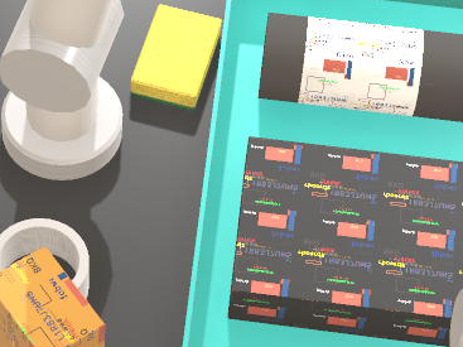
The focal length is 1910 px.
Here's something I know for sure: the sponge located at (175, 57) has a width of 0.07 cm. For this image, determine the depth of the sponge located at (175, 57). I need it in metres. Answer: 1.96 m.
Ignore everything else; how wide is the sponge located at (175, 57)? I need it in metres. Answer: Roughly 0.07 m. The 0.07 cm figure must have the wrong number or unit.
